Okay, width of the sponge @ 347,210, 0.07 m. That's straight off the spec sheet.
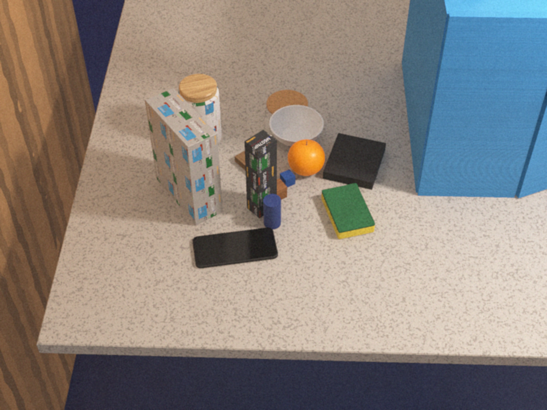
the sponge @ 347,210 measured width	0.07 m
